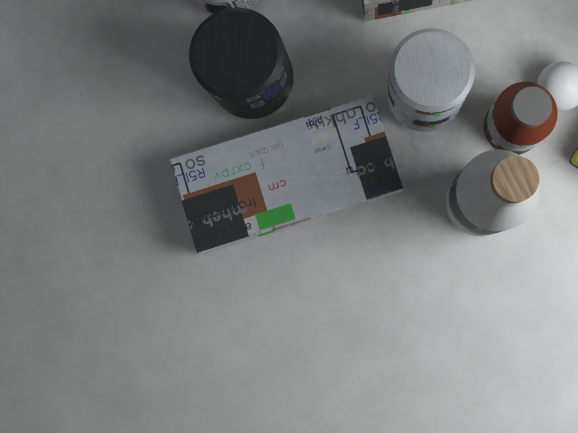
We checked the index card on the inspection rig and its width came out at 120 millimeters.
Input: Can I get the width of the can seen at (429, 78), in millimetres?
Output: 65 millimeters
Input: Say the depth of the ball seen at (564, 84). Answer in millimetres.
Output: 869 millimeters
